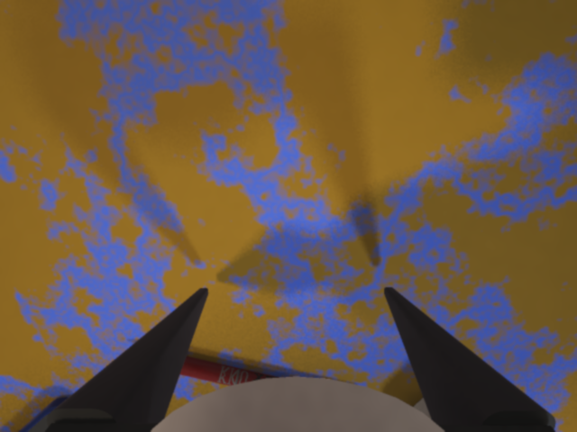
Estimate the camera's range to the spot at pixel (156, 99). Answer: About 10.9 cm.
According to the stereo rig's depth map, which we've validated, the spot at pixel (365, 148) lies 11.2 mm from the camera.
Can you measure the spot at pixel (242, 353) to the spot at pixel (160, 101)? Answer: About 11.4 cm.
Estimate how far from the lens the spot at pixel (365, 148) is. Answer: It looks closer to 11.2 cm, so I'd double-check that 11.2 mm.
